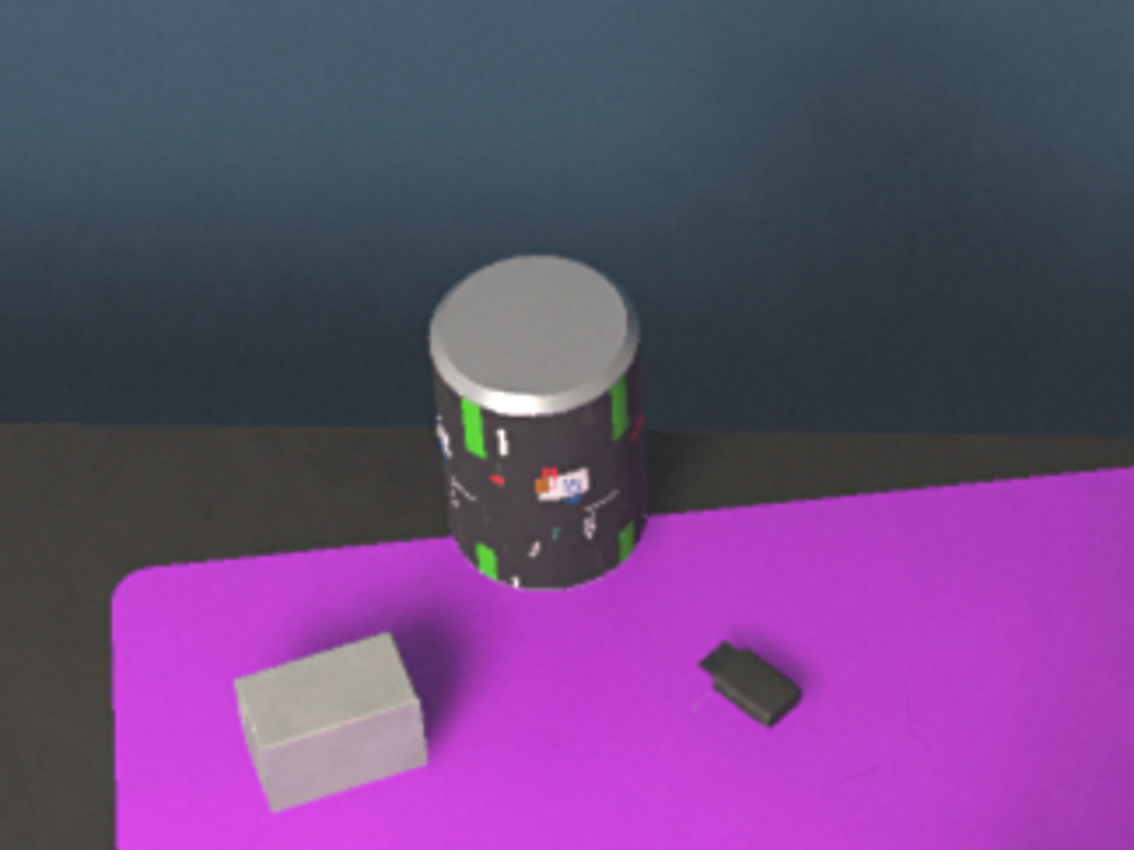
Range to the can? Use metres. approx. 1.38 m
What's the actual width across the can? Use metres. approx. 0.07 m
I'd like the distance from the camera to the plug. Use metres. approx. 1.42 m
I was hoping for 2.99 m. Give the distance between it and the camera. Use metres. approx. 1.42 m
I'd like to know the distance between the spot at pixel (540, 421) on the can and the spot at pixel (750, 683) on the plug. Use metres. approx. 0.13 m
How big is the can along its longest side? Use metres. approx. 0.12 m
